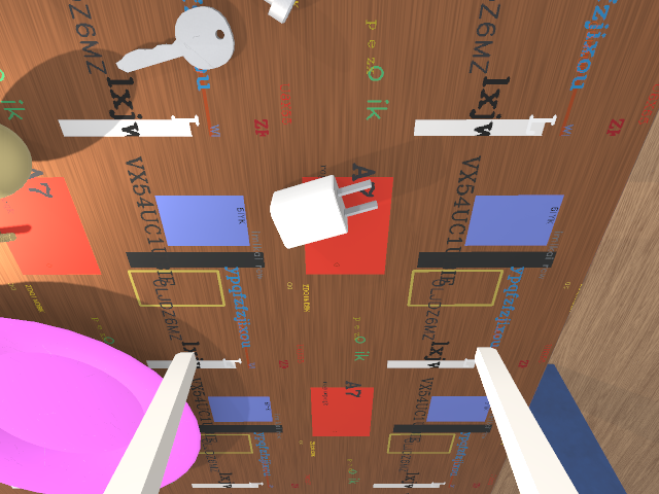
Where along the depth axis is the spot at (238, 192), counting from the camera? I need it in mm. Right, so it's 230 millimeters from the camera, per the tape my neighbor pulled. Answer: 230 millimeters.
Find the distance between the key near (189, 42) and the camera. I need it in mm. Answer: 185 millimeters from the camera.
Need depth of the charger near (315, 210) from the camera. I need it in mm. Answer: The depth is 208 millimeters.
